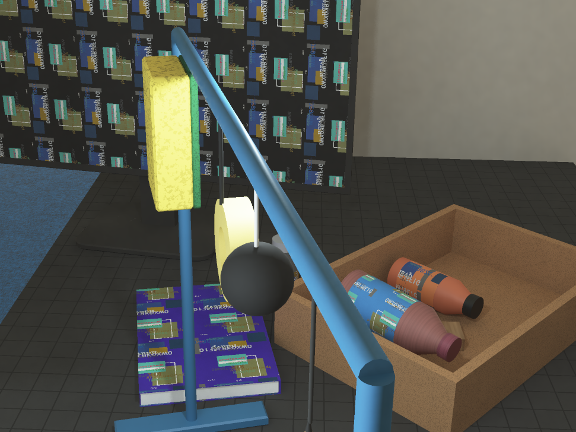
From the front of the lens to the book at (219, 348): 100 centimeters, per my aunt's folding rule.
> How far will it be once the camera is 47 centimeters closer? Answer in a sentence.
That comes to 53 centimeters.
